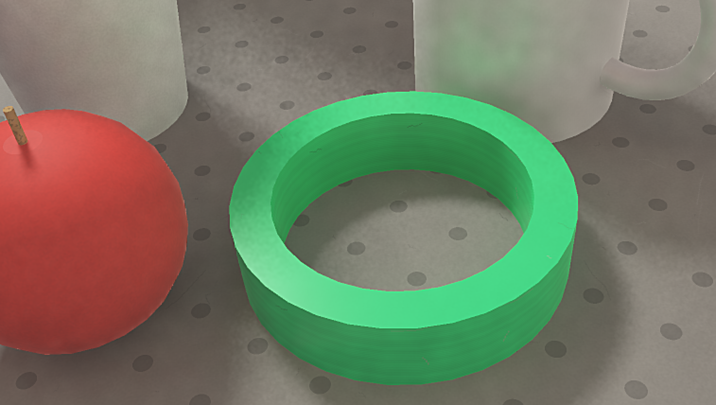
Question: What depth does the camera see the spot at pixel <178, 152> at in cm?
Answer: approximately 29.6 cm

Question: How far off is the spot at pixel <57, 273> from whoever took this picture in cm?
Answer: approximately 19.3 cm

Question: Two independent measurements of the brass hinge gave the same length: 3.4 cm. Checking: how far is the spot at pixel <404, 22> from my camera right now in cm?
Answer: approximately 35.2 cm

